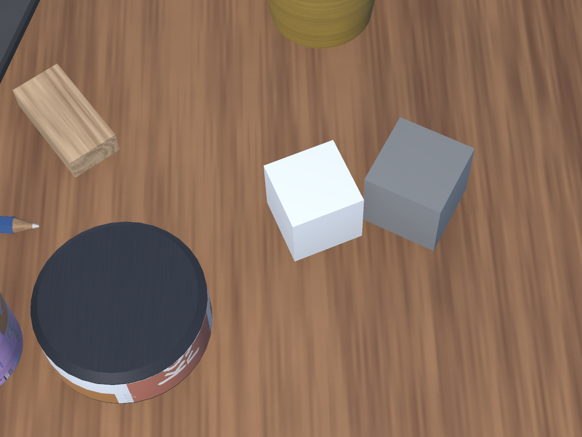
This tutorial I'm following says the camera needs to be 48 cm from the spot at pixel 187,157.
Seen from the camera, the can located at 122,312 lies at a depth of 55 cm.
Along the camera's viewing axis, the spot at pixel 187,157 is 63 cm out.
